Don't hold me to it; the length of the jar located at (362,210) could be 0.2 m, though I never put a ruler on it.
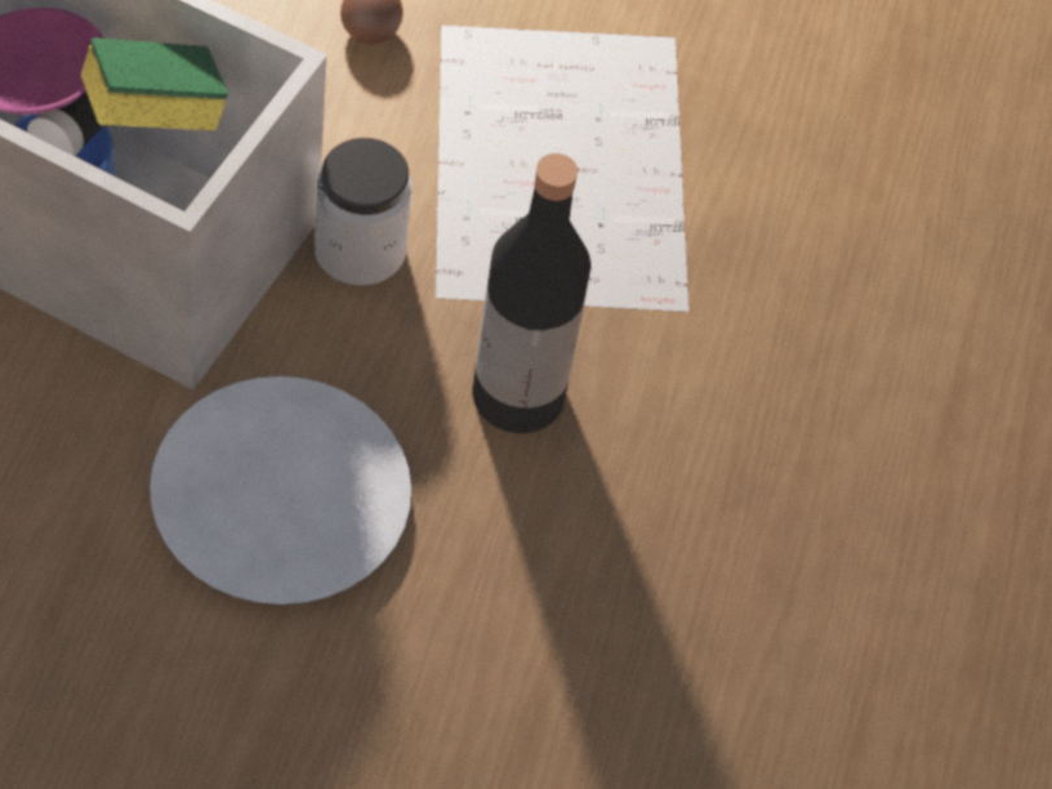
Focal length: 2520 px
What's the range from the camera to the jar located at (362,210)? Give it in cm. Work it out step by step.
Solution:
Actual size: about 12.7 cm
Endpoints: (357, 284), (368, 136)
Size in the image = sqrt((368 - 357)^2 + (284 - 136)^2) = 148 px
Distance from the camera = focal length * actual size / size in the image = 2520 * 12.7 / 148 = 216.2 cm
